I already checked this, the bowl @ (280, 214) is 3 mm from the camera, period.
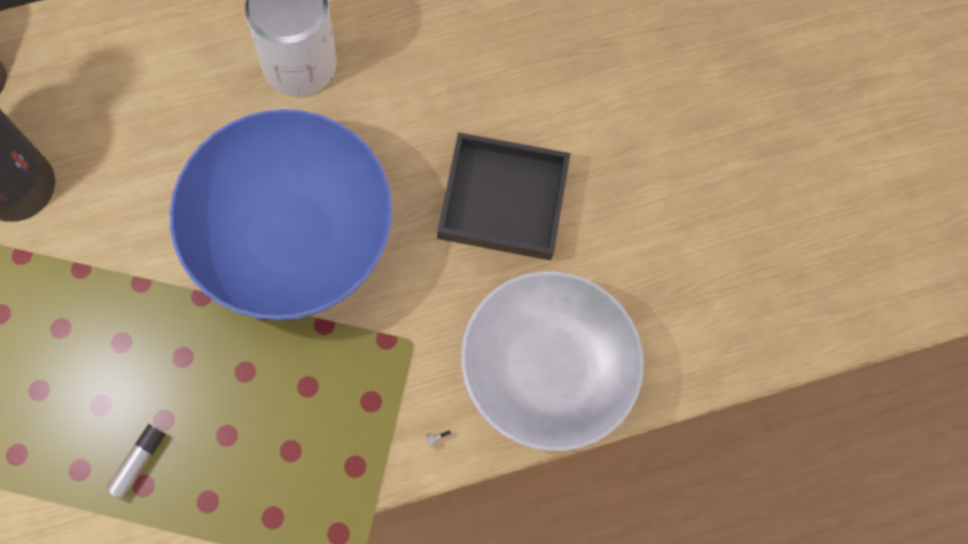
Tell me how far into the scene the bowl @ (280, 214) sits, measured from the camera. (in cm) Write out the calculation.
3 mm can't be right, so I'll go by the picture.
Physical size ≈ 19.6 cm
Endpoints: (170, 214), (390, 214)
Size in pixels = 390 - 170 = 220 px
Focal length ≈ 950 px
Depth = focal length · physical size / size in pixels = 950 · 19.6 / 220 = 84.6 cm
